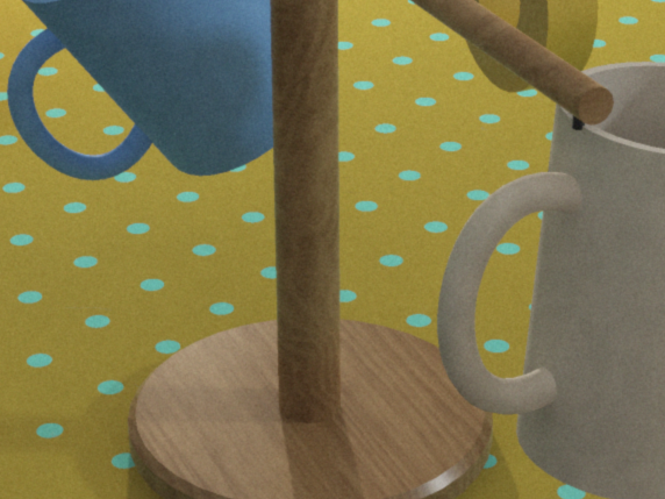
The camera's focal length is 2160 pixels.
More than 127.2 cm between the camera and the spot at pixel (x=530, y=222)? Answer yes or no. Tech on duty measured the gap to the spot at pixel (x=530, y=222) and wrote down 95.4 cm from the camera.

No

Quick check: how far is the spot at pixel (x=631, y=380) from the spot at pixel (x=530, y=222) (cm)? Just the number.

38

